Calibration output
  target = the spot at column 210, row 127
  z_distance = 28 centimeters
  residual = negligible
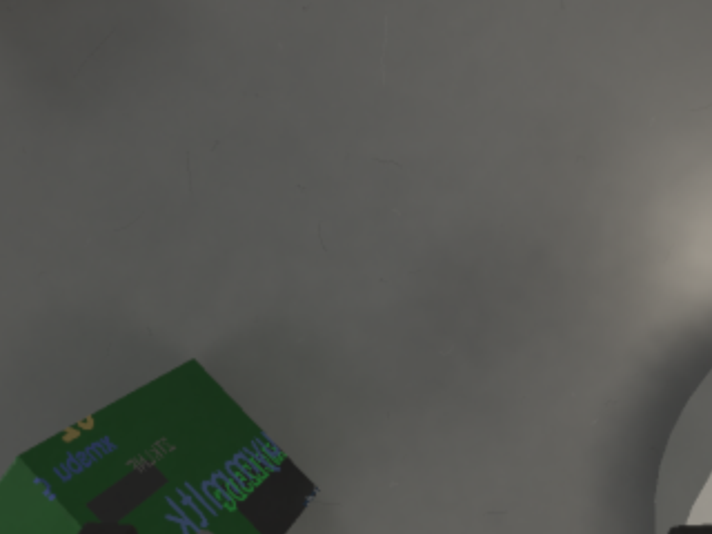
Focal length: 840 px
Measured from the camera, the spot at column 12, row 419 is 32 centimeters away.
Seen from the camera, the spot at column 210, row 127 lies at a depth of 28 centimeters.
